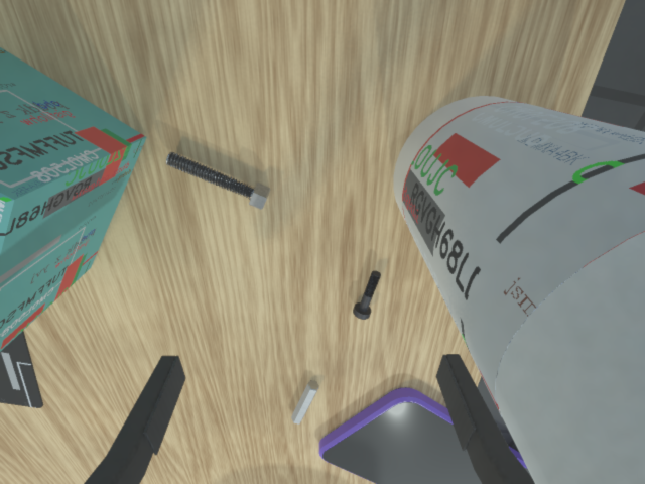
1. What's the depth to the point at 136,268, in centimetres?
Around 13.2 cm.
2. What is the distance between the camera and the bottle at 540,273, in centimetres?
About 4.1 cm from the camera.
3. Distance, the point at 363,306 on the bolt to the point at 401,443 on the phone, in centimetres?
10.1 cm or so.
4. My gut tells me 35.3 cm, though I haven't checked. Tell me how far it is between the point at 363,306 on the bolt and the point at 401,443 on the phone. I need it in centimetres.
They're about 10.1 cm apart.
